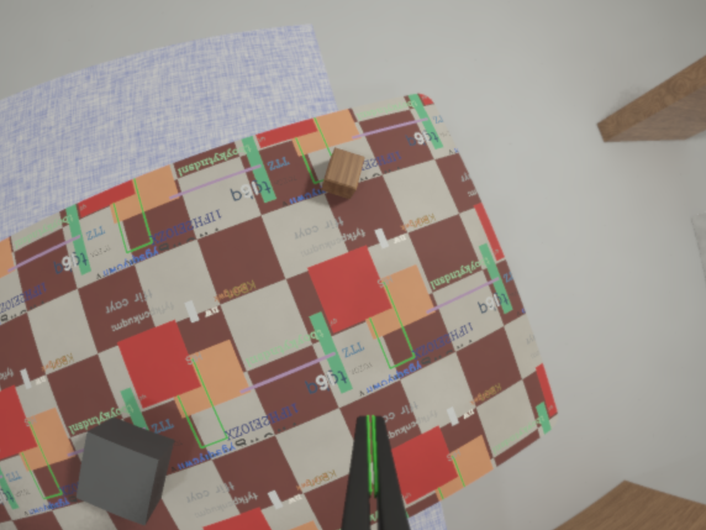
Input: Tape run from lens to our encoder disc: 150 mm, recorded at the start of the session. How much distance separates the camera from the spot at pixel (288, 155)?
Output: 302 mm.
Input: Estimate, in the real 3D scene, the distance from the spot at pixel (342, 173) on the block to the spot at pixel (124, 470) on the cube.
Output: 246 mm.
